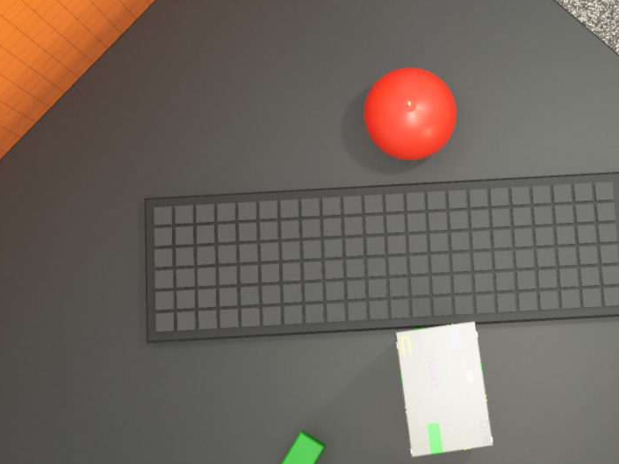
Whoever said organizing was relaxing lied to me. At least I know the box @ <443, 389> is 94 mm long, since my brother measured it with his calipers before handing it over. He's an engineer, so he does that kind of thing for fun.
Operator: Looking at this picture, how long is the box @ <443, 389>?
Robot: 94 mm
